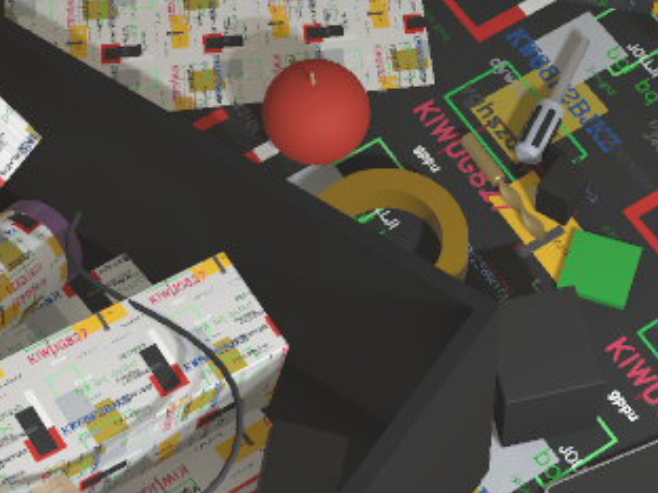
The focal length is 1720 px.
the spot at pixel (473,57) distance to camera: 121 cm
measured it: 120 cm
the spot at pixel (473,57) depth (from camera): 120 cm
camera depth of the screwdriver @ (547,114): 115 cm
